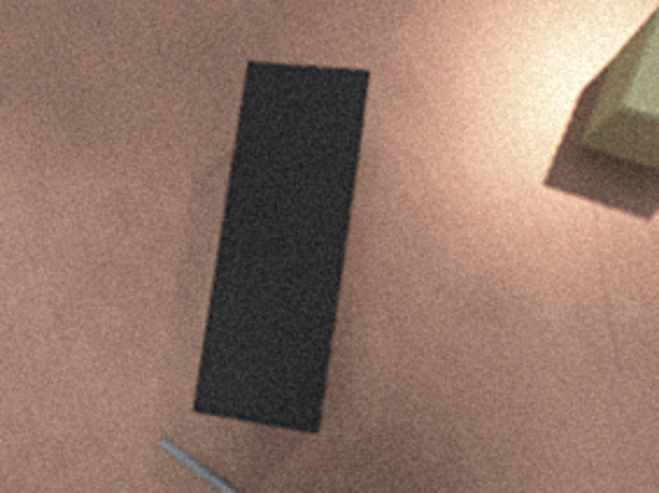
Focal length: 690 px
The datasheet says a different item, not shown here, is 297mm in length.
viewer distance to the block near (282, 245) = 179mm.
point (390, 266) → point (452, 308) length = 23mm.
